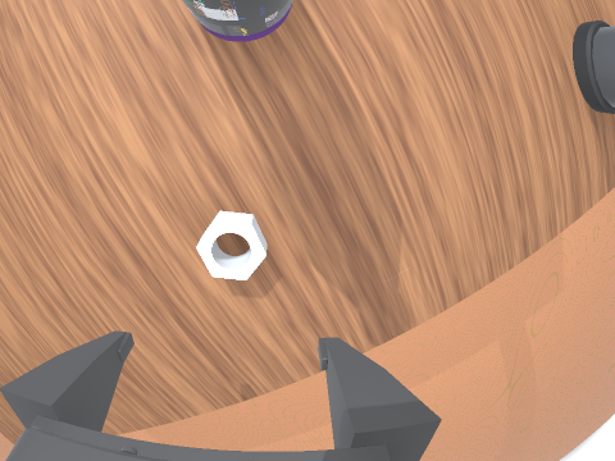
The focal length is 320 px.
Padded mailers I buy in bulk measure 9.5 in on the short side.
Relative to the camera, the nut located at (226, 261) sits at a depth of 8.1 in.
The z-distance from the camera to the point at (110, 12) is 5.9 in.
